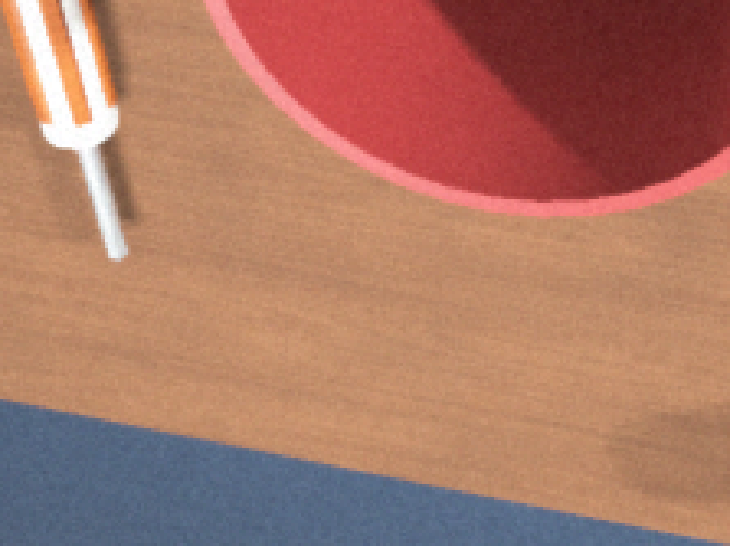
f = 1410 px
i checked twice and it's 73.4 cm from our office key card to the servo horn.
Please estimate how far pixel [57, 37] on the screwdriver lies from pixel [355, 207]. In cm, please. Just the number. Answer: 8.7
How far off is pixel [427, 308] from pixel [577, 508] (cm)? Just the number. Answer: 9.8
